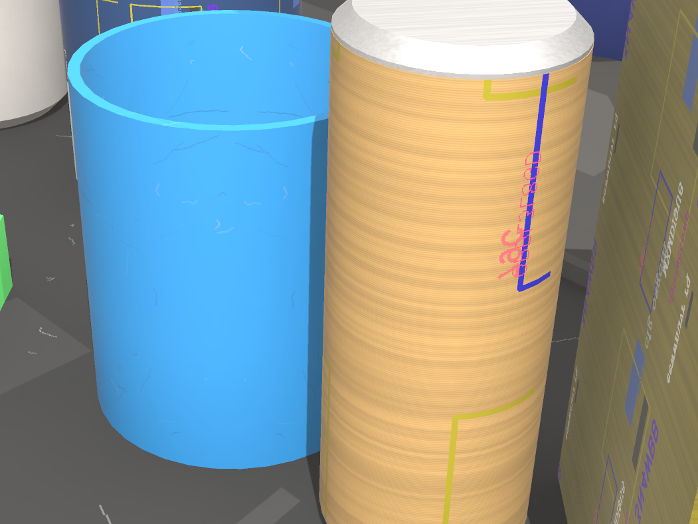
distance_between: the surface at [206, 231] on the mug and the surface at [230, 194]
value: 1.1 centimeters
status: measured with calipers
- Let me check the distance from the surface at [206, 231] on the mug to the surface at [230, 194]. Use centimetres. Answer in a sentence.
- I get 1.1 centimeters.
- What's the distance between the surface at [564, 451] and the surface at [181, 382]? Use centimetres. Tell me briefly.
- Straight line: 9.7 centimeters.
